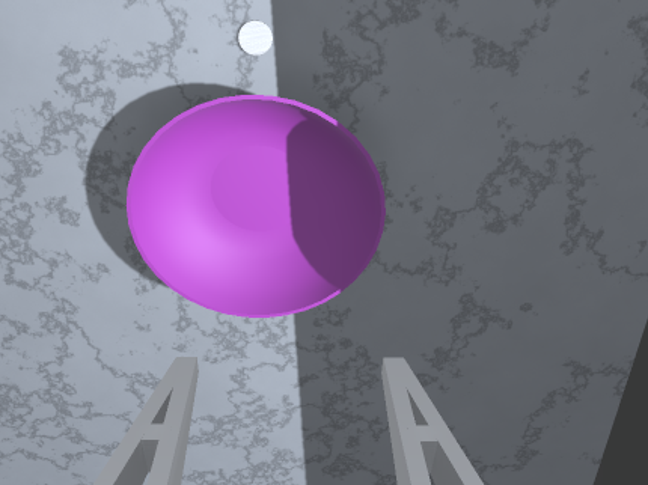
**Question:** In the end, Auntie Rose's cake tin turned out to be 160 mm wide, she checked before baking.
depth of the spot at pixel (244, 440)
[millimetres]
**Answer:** 588 mm, roughly.

